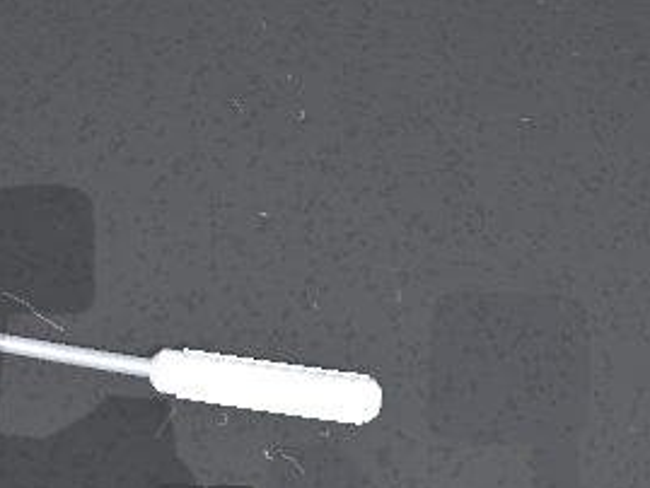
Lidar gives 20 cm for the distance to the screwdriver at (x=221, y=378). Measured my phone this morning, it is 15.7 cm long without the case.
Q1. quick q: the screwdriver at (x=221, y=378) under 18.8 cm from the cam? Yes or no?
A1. No

